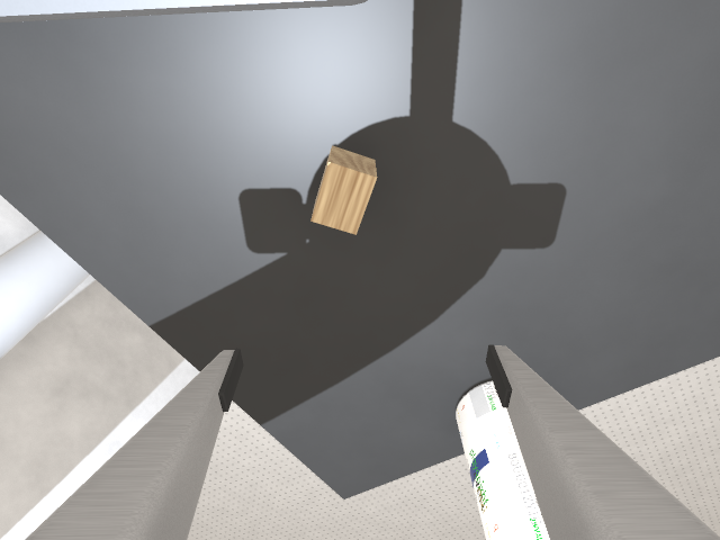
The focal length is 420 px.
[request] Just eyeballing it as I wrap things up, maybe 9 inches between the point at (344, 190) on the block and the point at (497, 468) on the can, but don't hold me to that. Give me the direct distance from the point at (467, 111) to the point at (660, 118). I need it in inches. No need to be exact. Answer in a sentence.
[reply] The Euclidean distance from the point at (467, 111) to the point at (660, 118) measures 4 inches.
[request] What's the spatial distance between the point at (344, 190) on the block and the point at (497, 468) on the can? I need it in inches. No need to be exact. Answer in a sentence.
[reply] The direct distance between the point at (344, 190) on the block and the point at (497, 468) on the can works out to 7 inches.
